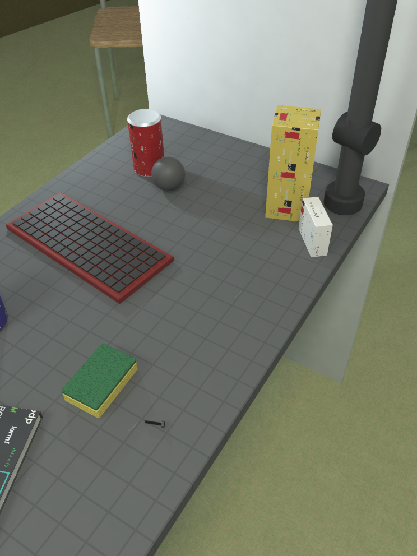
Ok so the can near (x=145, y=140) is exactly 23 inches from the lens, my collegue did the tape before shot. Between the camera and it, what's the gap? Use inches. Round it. 23
